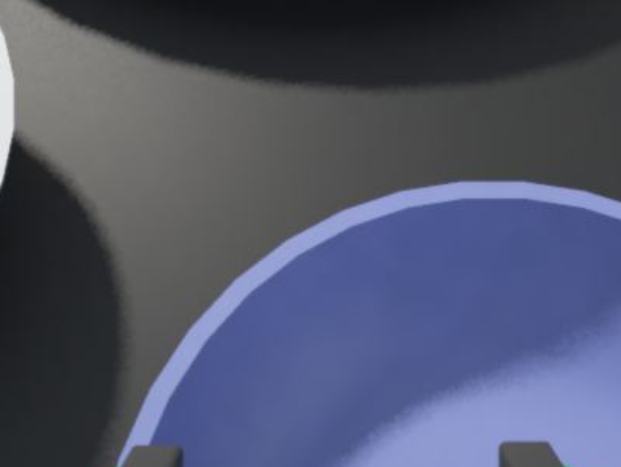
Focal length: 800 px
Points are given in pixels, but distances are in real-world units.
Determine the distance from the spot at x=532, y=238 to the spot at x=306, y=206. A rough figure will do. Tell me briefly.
Approximately 2 inches.
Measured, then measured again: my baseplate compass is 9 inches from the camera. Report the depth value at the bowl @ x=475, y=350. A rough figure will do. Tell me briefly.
Looks like 6 inches.
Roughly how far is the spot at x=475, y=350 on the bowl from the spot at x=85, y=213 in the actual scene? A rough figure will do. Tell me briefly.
About 3 inches apart.
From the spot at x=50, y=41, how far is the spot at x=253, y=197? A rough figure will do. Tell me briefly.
Approximately 2 inches.
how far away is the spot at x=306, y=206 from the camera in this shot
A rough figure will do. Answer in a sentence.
The spot at x=306, y=206 sits about 6 inches away.
